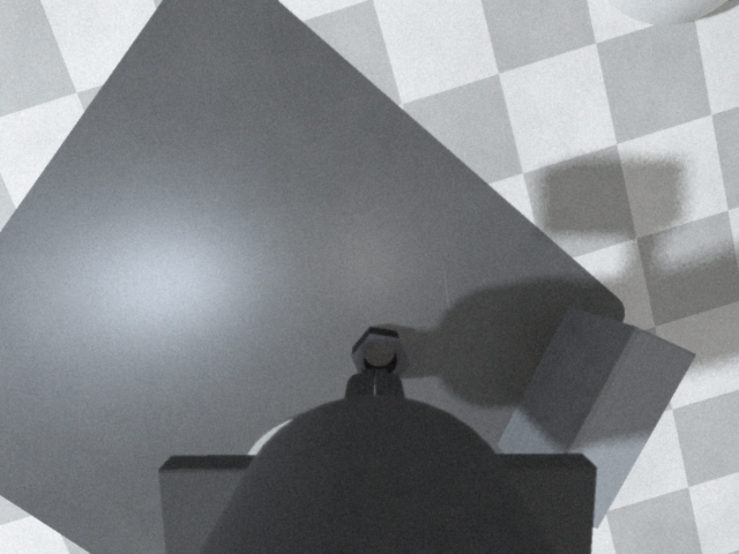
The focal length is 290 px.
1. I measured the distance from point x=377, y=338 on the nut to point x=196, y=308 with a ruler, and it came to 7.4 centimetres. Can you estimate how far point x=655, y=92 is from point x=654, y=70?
0.8 centimetres
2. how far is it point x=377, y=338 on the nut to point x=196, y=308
7.4 centimetres
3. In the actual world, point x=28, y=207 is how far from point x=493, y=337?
19.2 centimetres
